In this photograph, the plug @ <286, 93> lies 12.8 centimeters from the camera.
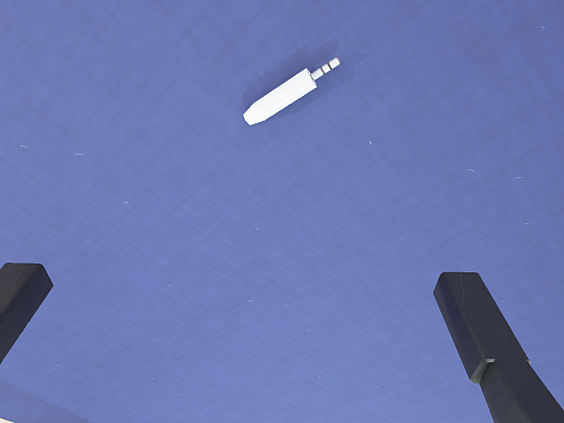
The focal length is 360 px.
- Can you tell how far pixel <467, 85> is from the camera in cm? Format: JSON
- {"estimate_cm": 13.2}
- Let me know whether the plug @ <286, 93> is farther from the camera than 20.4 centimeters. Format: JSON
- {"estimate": false}
